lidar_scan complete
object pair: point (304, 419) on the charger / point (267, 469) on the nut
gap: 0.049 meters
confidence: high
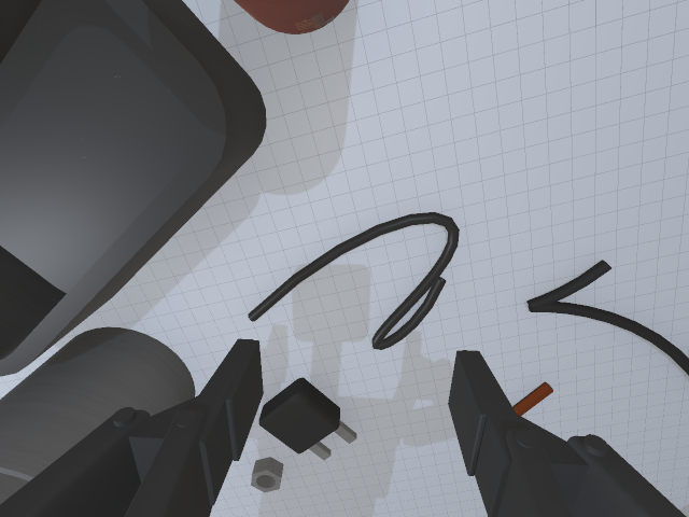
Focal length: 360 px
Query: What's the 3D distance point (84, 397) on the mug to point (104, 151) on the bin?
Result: Straight line: 0.093 meters.
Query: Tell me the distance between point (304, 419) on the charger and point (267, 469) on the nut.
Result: 0.049 meters
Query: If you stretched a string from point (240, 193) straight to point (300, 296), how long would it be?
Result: It comes to 0.052 meters.
